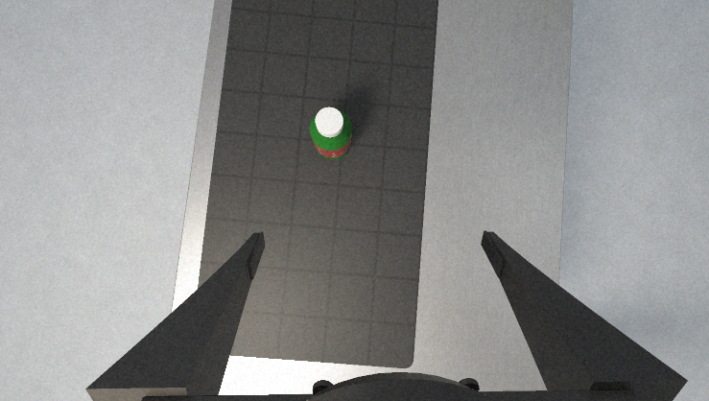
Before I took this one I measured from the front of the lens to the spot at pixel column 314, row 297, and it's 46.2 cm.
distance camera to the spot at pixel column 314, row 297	46.2 cm
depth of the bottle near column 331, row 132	37.6 cm
